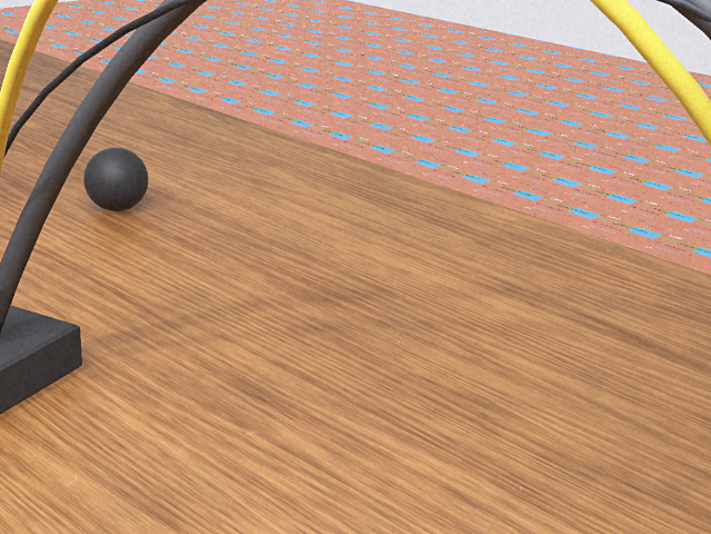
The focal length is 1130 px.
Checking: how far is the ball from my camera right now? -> ~87.4 cm
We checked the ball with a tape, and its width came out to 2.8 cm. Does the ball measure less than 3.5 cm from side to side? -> yes
